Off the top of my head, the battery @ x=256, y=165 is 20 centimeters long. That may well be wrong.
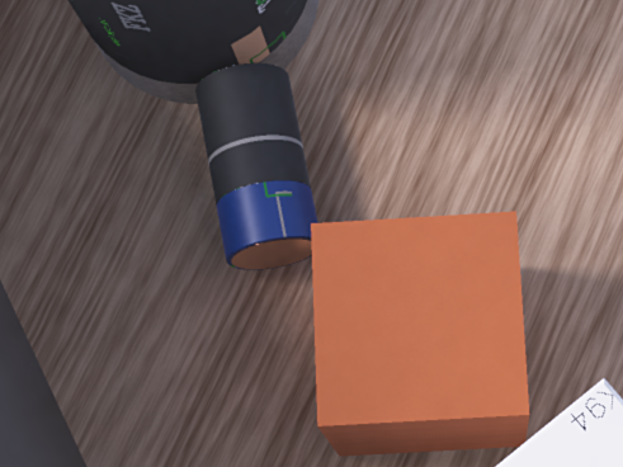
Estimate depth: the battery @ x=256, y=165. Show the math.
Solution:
True size: about 5.4 cm
Edge pixels: (240, 65), (276, 266)
Apparent size = sqrt((276 - 240)^2 + (266 - 65)^2) = 204 px
Focal length: about 1460 px
Distance = focal length * true size / apparent size = 1460 * 5.4 / 204 = 38.6 cm
